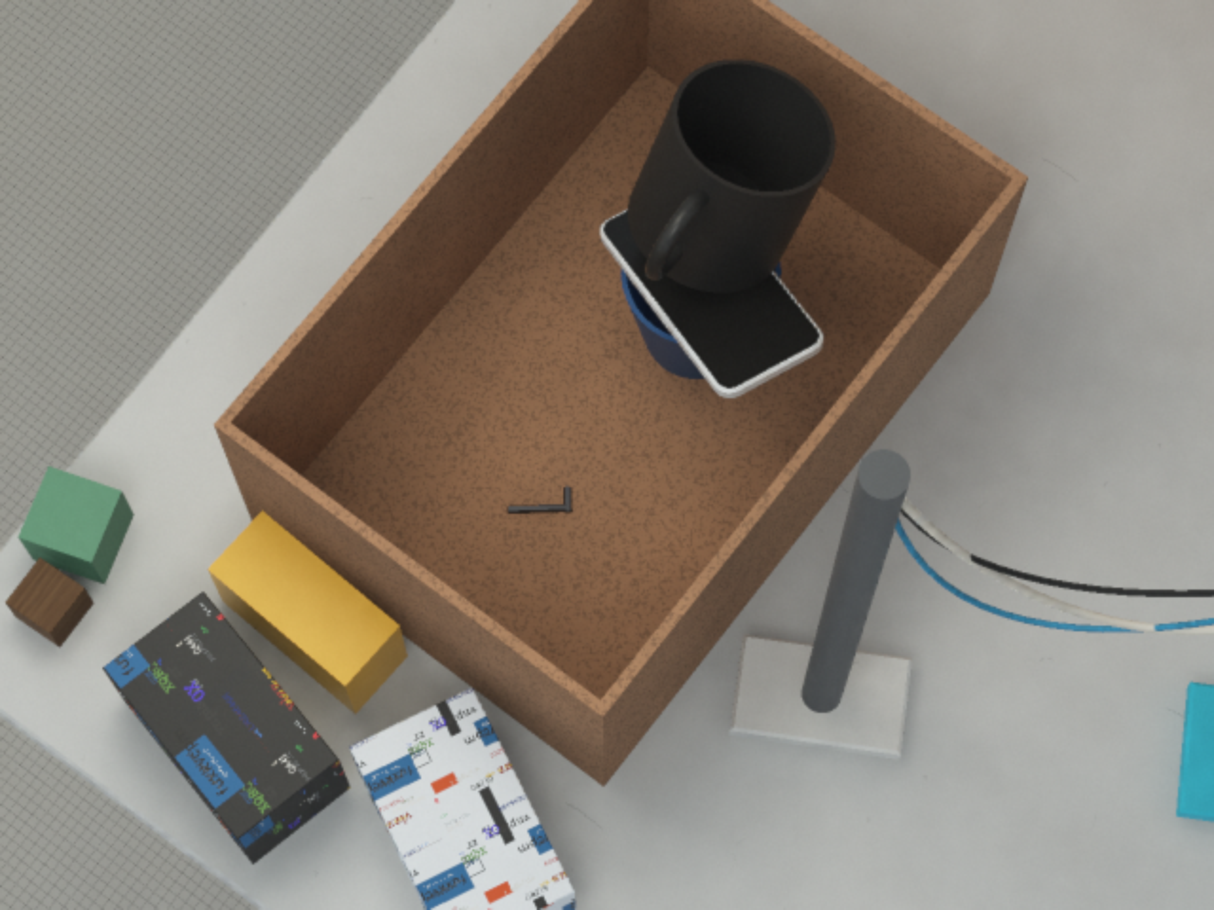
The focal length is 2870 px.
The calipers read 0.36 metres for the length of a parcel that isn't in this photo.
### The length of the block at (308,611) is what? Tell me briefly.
The true length of the block at (308,611), not its pixel size, is 0.12 metres.

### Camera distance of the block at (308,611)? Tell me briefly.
The camera sees the block at (308,611) at a depth of 1.59 metres.

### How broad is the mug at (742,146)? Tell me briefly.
In reality, the mug at (742,146) is 0.09 metres wide.

